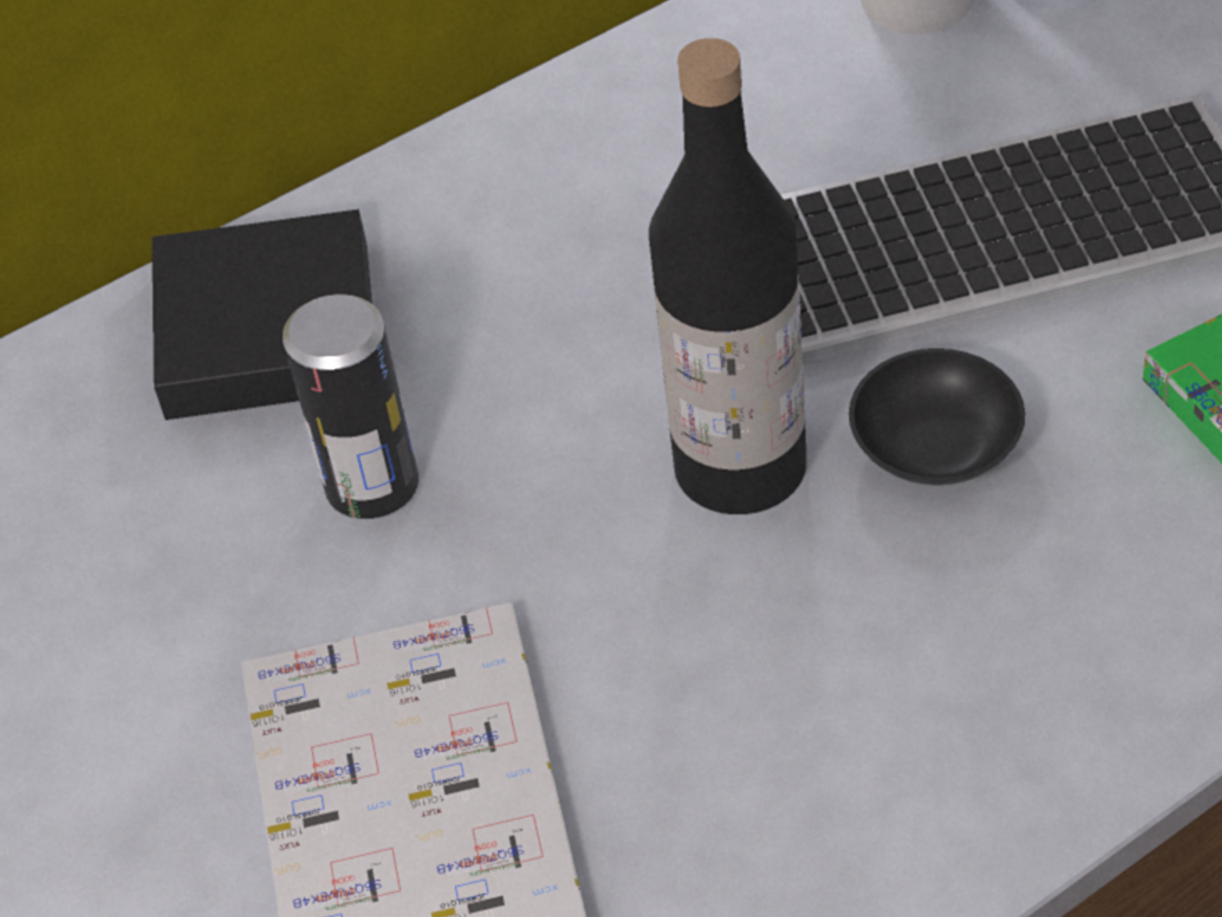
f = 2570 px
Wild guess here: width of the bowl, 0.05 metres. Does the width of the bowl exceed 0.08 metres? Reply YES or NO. YES
